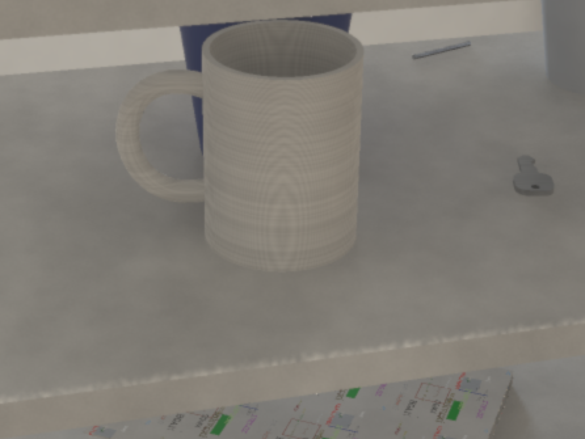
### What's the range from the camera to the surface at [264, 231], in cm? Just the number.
58

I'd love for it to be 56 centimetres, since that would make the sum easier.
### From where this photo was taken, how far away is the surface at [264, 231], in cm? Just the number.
58

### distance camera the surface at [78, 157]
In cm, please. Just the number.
68

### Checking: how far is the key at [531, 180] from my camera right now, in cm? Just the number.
66

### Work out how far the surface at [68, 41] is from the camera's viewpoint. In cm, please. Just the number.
406

